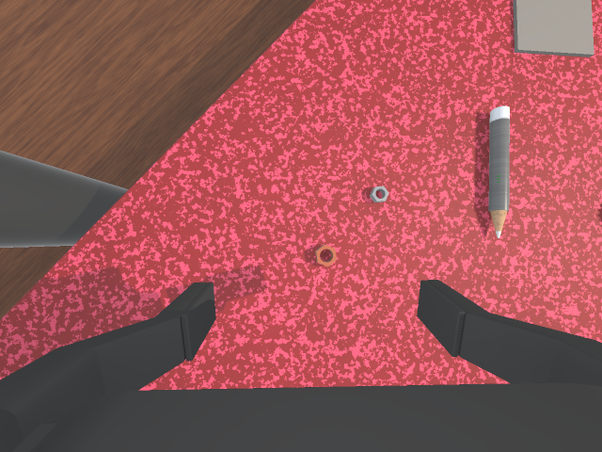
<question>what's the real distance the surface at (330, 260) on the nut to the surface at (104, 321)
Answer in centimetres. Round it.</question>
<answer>19 cm</answer>
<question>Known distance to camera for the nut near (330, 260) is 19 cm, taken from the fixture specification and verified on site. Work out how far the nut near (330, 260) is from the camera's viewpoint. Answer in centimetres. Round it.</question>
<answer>19 cm</answer>
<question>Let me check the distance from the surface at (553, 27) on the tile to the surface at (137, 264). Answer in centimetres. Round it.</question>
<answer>43 cm</answer>
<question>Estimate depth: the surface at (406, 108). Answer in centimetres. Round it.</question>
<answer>21 cm</answer>
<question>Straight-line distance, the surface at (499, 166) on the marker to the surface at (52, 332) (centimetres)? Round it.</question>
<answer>39 cm</answer>
